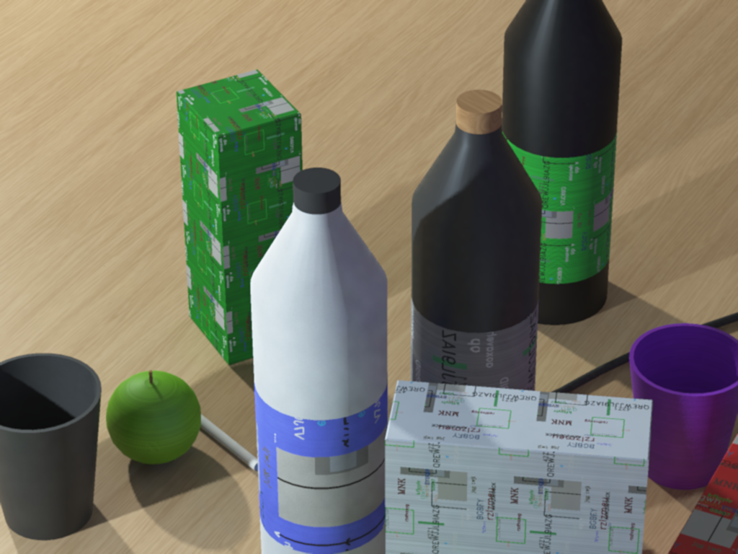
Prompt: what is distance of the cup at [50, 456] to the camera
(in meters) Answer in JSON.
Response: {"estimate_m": 1.71}

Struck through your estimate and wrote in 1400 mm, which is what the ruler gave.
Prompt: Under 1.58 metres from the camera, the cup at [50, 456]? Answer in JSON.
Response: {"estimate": true}

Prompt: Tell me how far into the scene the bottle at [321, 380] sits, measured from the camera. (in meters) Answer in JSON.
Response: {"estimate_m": 1.31}

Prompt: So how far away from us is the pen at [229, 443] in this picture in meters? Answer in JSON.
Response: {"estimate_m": 1.51}

